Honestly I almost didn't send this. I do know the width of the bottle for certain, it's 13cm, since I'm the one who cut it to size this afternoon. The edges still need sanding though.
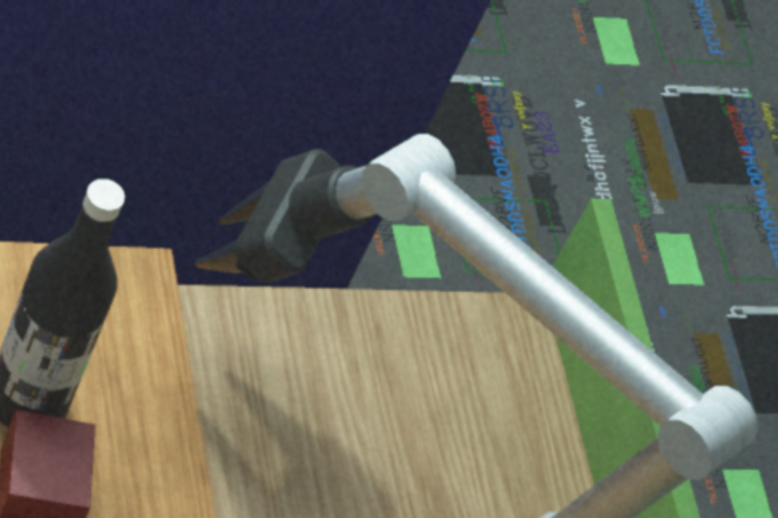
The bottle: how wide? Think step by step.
Physical size = 13.0 cm (as stated)
So the width is 13.0 cm.
